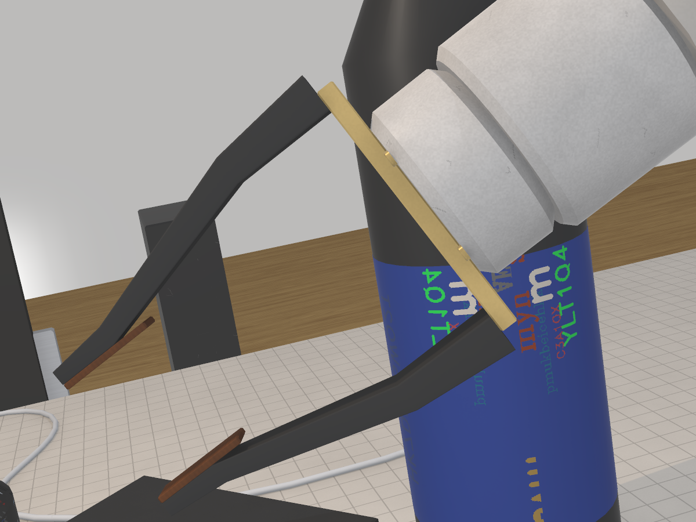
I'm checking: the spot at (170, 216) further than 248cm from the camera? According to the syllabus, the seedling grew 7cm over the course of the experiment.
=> No
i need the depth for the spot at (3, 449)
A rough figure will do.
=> In camera coordinates, the spot at (3, 449) has a depth of 70cm.
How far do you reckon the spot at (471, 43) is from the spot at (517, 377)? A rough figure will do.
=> Straight-line distance, the spot at (471, 43) to the spot at (517, 377): 14cm.
